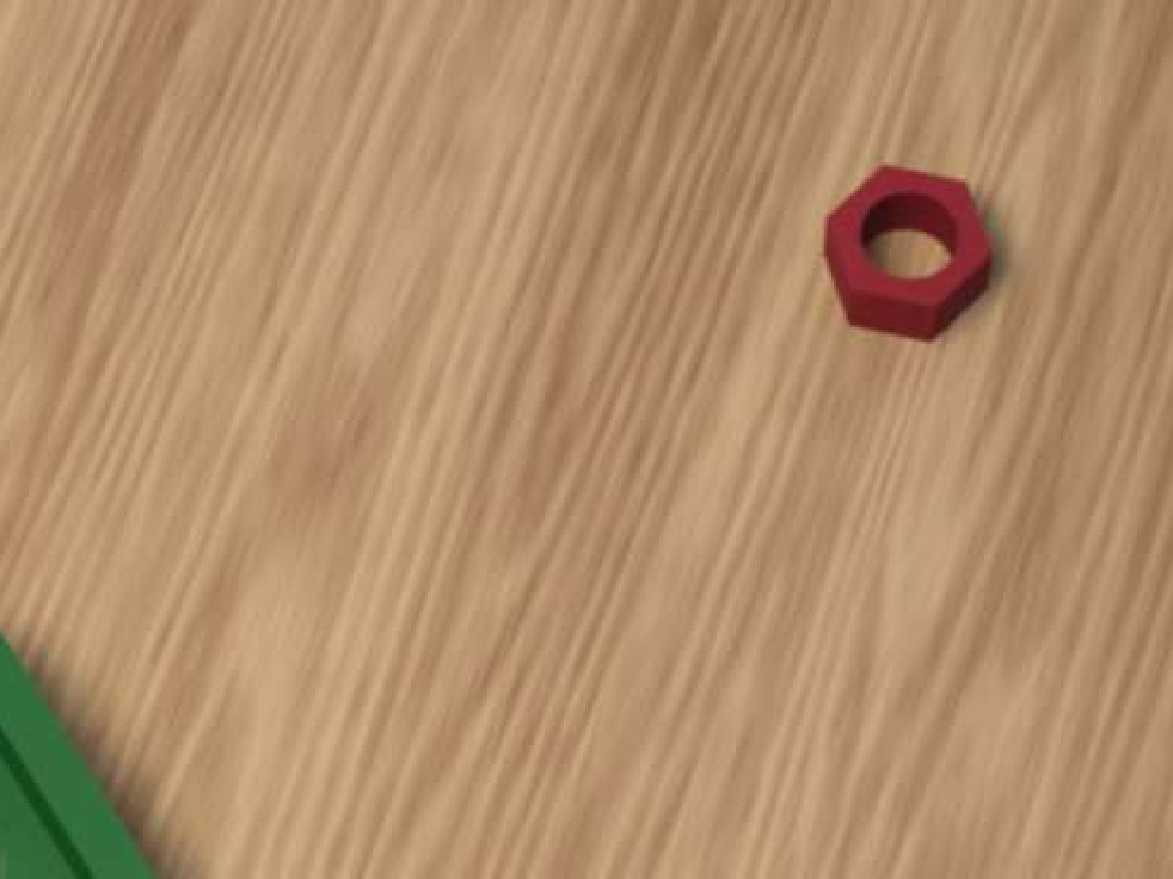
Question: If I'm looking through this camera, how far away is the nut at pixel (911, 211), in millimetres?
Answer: 708 mm

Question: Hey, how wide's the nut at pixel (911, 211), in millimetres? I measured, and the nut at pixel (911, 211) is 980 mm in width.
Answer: That 980 mm doesn't fit this picture. I'd estimate 22 mm.

